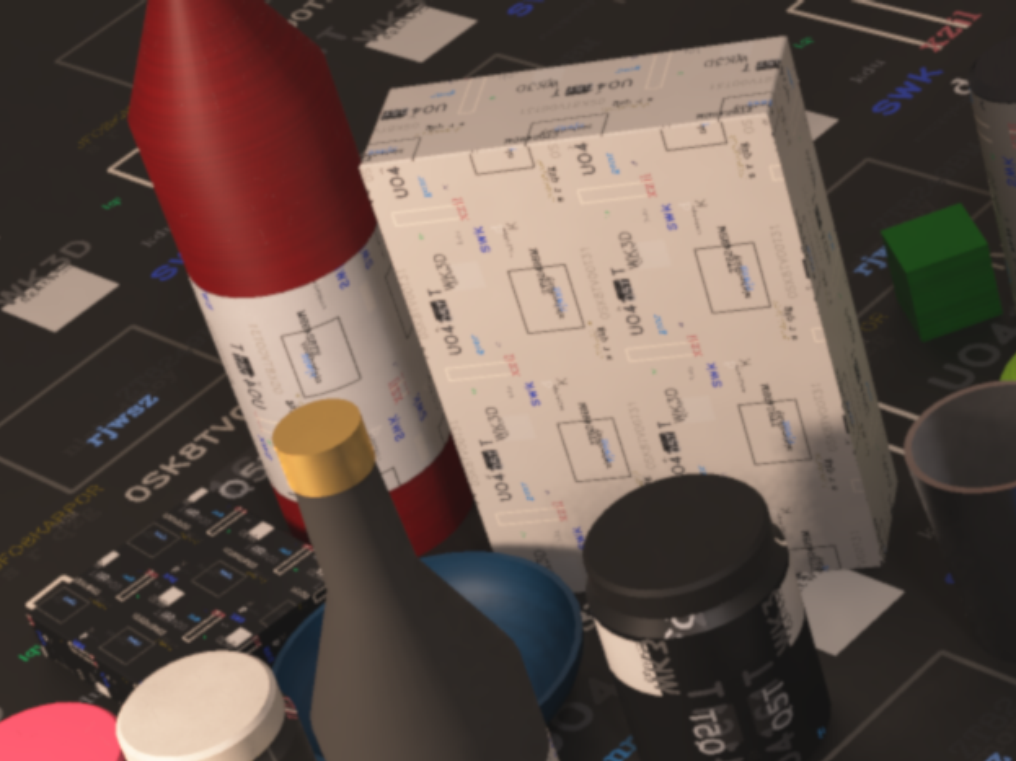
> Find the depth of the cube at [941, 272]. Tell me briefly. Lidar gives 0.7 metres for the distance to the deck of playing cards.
Approximately 1.54 metres.
